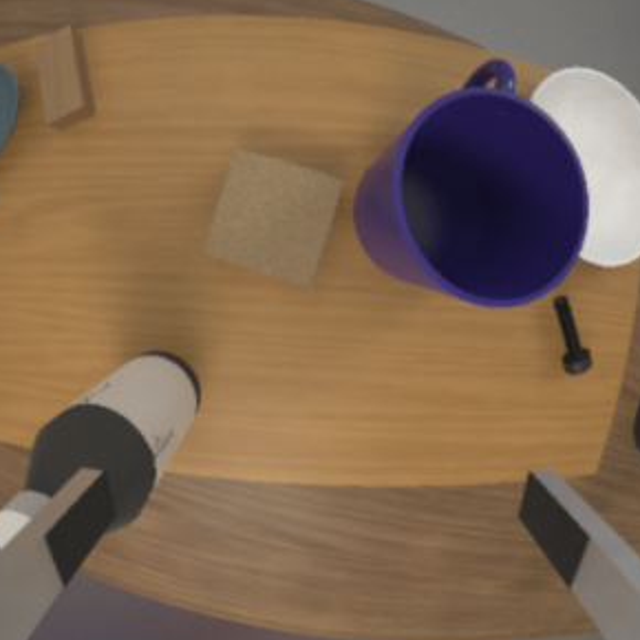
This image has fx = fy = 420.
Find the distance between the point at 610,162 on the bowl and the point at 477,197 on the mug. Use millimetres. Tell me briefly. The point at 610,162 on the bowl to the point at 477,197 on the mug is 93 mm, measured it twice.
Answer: No need to estimate: it's 93 mm.
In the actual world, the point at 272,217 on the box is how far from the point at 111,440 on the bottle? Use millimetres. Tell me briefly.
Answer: Straight line: 106 mm.
